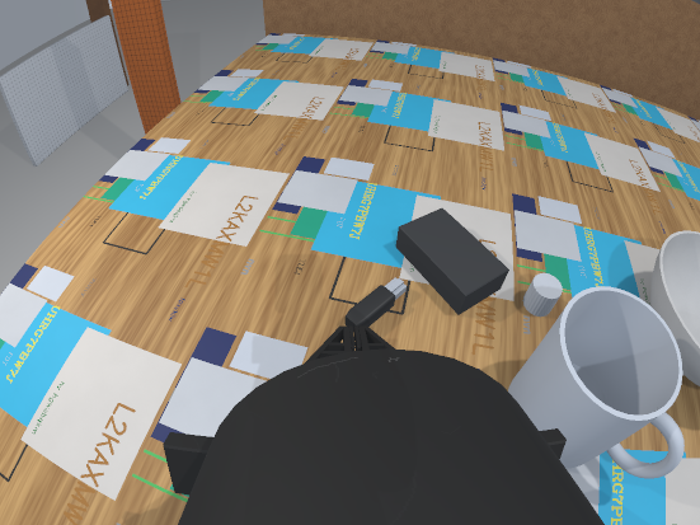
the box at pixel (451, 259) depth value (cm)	30.5
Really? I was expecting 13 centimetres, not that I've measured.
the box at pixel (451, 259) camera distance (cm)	30.5
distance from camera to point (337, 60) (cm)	63.9
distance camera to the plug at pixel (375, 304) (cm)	29
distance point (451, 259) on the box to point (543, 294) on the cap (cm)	7.6
